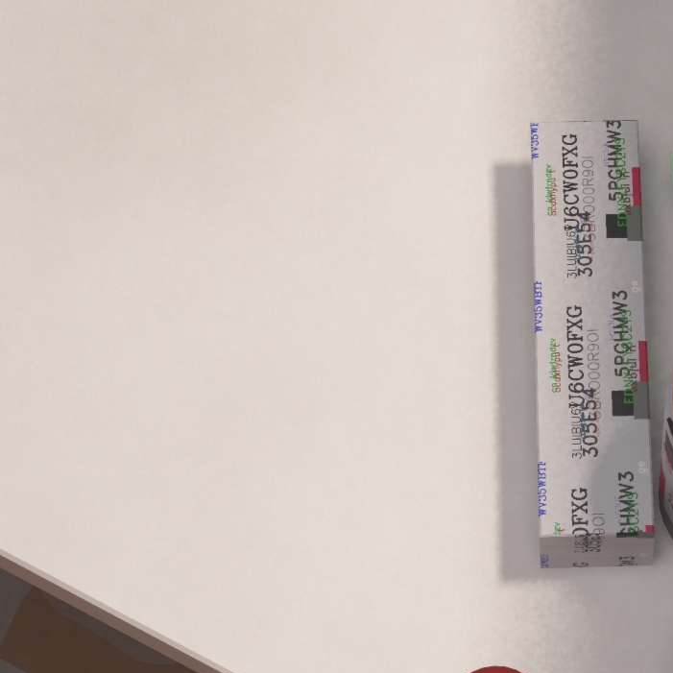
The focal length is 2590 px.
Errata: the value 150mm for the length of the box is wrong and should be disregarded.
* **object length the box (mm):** 194
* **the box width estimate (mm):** 46
